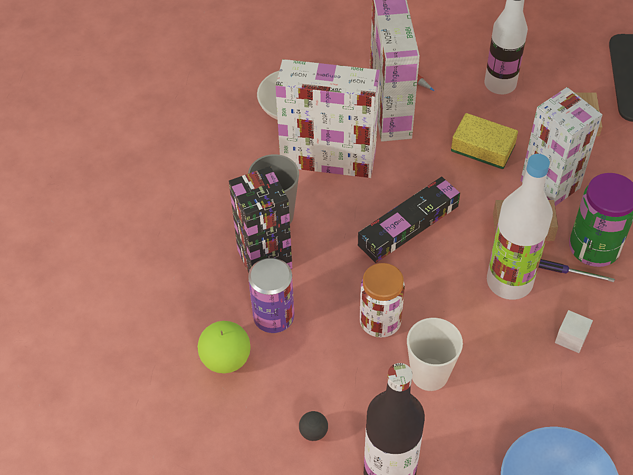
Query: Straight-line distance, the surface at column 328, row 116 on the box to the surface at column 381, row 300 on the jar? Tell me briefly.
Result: Straight line: 0.34 m.
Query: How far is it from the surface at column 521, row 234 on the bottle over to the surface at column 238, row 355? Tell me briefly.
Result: Estimated: 0.46 m.
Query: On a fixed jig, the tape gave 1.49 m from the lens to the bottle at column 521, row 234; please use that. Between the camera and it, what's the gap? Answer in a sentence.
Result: The camera is 1.49 m from the bottle at column 521, row 234.
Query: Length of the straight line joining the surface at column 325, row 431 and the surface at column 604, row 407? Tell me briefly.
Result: Straight line: 0.4 m.
